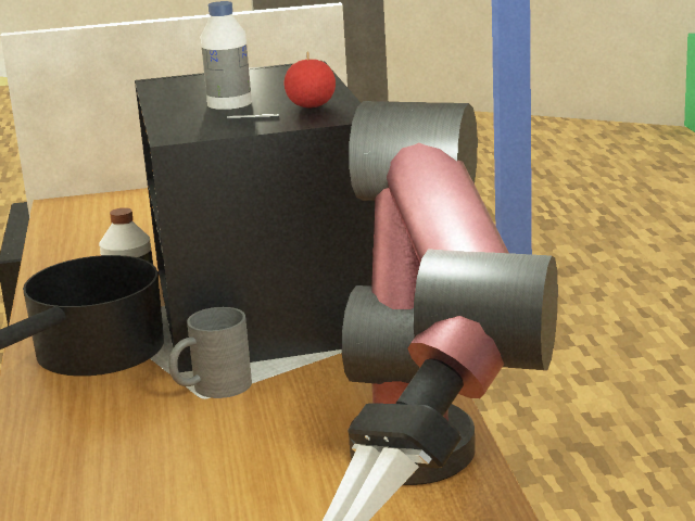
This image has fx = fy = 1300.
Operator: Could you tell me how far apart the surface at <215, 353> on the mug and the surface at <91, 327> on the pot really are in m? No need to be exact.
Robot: 0.2m.
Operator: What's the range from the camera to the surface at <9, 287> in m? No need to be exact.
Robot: 2.8m.
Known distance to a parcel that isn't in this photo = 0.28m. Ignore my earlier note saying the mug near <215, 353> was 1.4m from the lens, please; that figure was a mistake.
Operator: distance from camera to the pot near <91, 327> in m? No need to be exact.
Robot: 1.6m.
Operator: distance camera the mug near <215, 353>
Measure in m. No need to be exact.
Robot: 1.5m.
